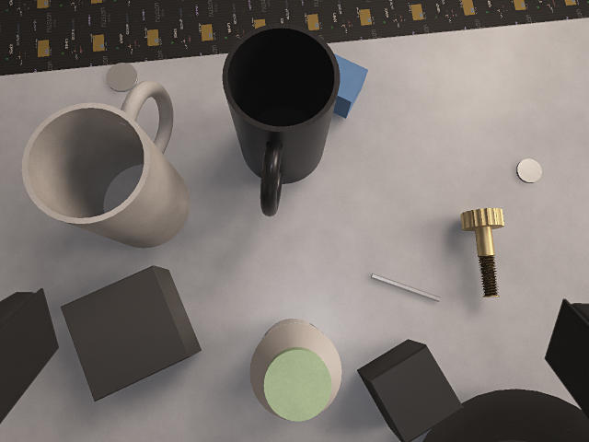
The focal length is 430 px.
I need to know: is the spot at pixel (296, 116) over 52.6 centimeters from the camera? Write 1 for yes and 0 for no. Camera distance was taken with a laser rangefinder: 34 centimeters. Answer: 0.
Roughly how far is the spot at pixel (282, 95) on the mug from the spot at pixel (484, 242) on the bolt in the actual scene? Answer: 18.2 centimeters.
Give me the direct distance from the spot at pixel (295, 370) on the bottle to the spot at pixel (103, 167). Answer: 20.6 centimeters.
